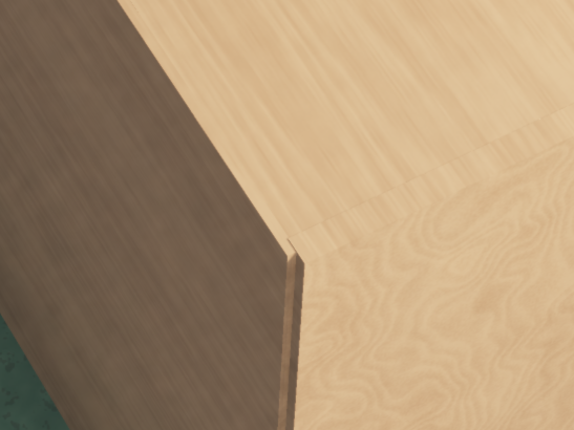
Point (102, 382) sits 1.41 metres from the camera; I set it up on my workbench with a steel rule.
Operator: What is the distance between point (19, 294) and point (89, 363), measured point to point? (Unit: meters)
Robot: 0.09
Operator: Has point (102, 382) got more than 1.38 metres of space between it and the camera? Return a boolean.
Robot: True
